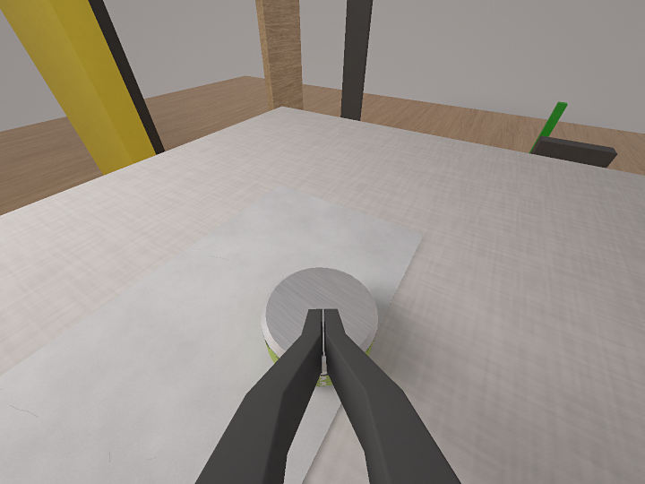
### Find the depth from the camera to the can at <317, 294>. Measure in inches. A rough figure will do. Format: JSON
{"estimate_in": 8}

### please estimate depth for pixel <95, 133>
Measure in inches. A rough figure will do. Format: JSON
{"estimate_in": 58}

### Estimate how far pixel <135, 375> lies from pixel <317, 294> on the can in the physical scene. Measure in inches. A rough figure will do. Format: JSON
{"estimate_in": 6}

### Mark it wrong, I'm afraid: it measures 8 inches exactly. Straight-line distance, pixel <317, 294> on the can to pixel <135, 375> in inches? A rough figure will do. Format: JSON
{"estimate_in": 8}

